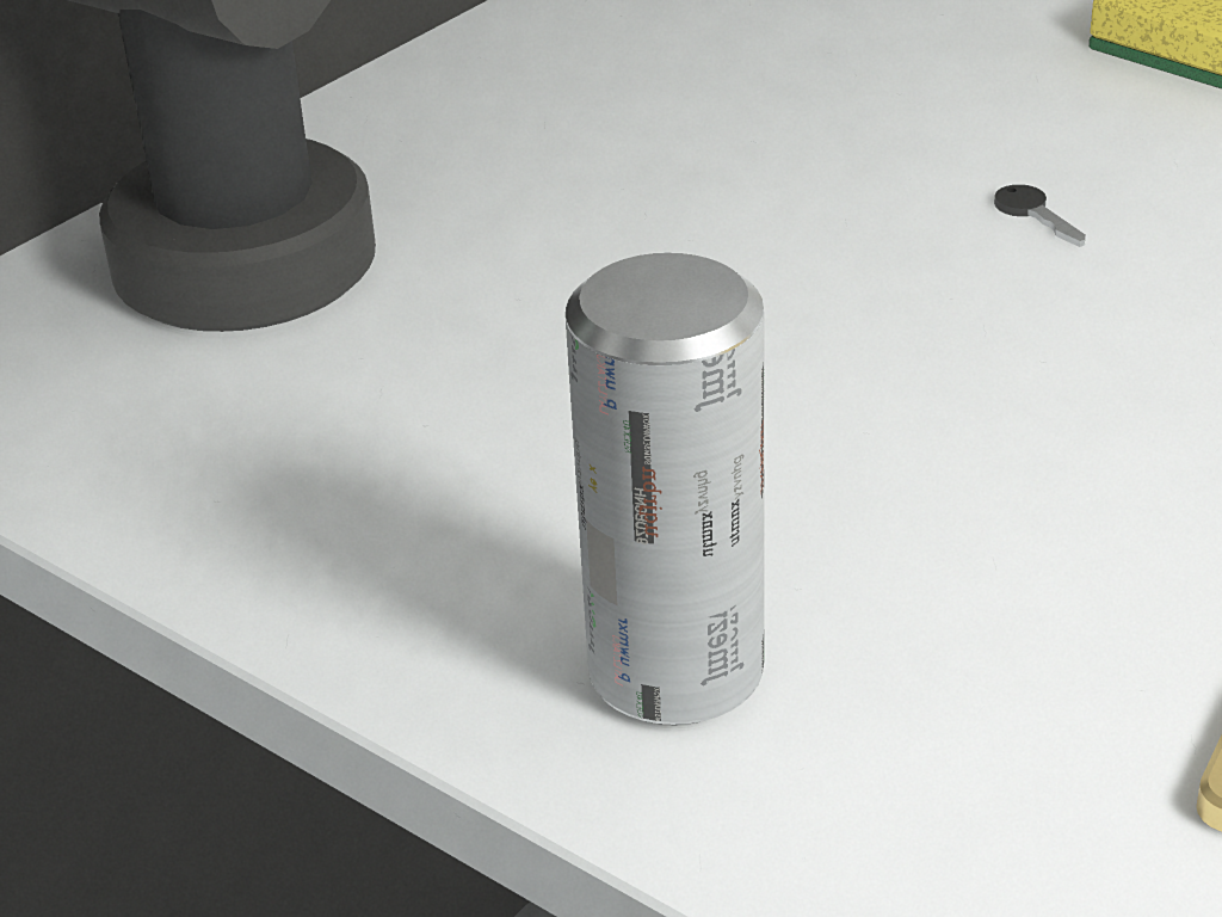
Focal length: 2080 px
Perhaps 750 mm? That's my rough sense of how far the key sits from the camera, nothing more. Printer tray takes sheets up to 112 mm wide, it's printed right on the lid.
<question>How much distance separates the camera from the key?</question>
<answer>848 mm.</answer>
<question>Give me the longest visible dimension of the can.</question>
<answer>139 mm.</answer>
